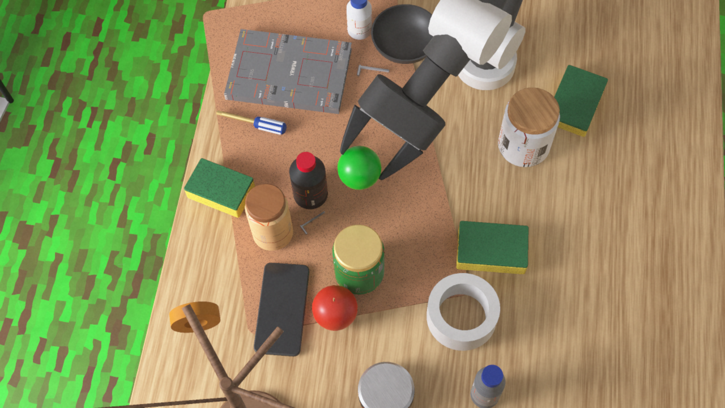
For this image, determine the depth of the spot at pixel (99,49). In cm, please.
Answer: 278 cm.
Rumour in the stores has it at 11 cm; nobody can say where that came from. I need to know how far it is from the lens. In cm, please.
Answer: 278 cm.
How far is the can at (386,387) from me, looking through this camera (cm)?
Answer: 144 cm.
